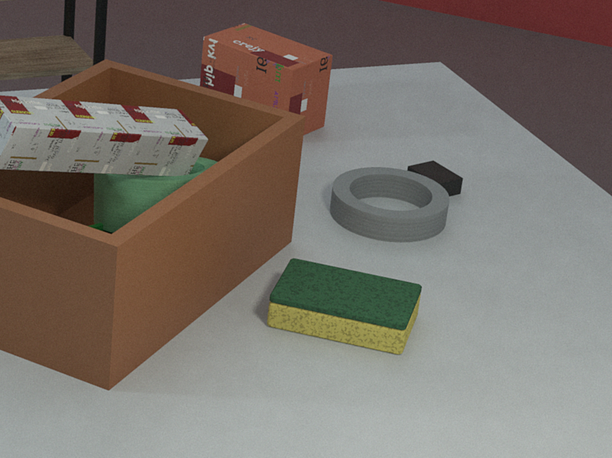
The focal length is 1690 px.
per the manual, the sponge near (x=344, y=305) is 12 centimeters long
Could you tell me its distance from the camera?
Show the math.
Physical size = 12.0 cm (as stated)
Edges: (272, 290), (415, 320)
Size in pixels = sqrt((415 - 272)**2 + (320 - 290)**2) = 146 px
Distance from the camera = focal length * physical size / size in pixels = 1690 * 12.0 / 146 = 138.9 cm
